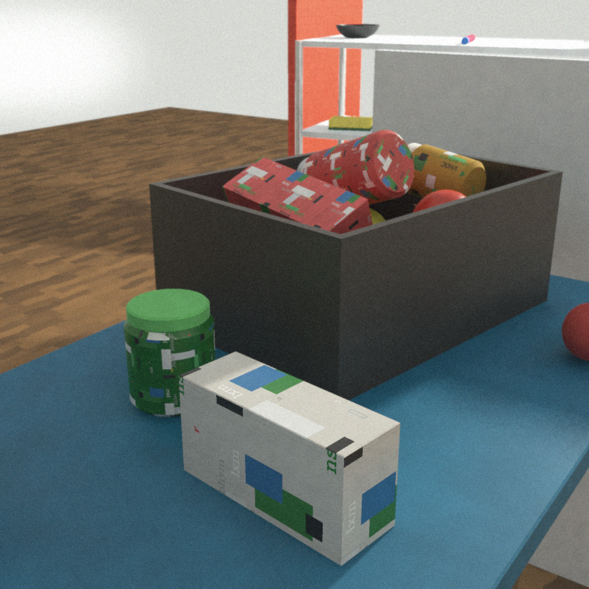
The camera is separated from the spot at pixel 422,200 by 0.955 m.
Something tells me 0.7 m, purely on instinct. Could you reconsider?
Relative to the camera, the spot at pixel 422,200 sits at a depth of 0.955 m.
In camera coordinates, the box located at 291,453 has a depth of 0.567 m.
